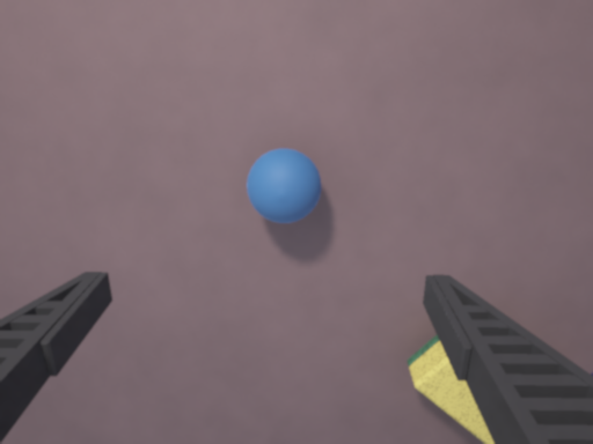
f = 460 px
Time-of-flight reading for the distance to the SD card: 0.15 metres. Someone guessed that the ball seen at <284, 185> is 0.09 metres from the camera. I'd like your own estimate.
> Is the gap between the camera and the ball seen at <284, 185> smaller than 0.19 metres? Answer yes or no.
No.
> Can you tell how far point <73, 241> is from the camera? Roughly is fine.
0.28 metres.
